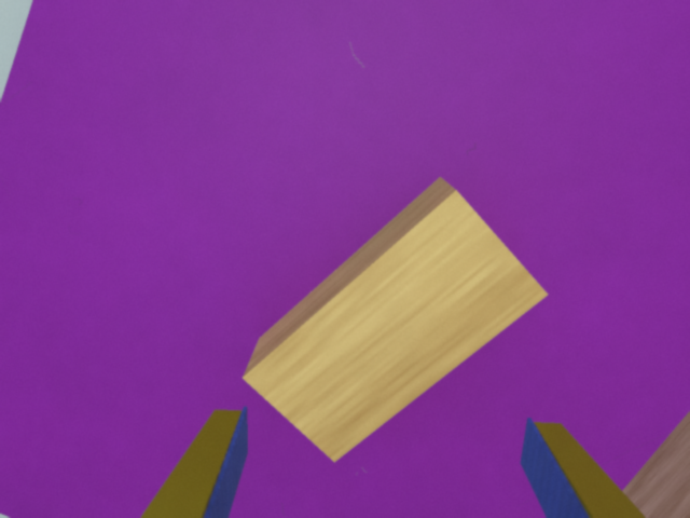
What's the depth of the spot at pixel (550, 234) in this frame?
Around 160 mm.

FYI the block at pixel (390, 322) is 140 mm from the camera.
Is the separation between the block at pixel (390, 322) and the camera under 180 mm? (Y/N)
Y.

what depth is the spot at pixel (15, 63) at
Around 148 mm.

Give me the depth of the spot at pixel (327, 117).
Around 150 mm.

